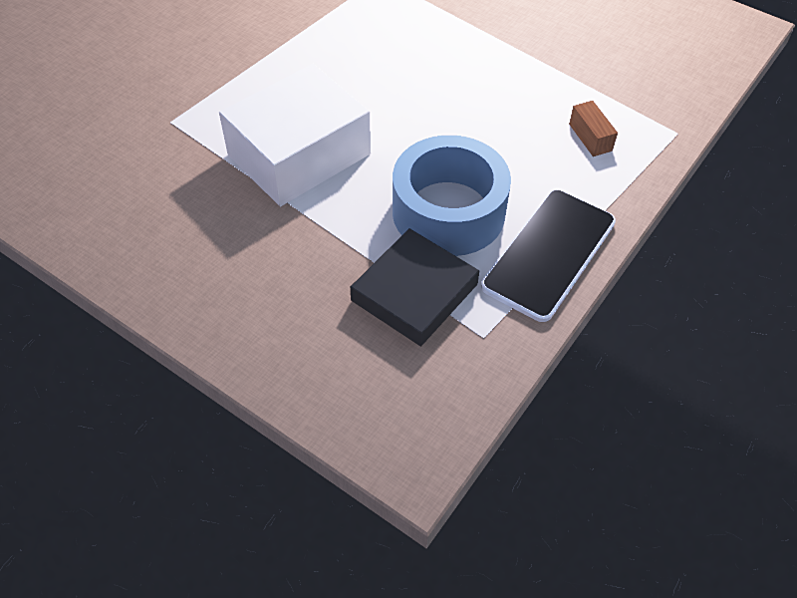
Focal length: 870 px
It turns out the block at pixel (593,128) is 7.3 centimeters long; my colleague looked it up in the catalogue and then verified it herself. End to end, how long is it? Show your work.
Actual size ~ 7.3 cm (your figure)
No estimate is needed, so the answer is 7.3 cm.
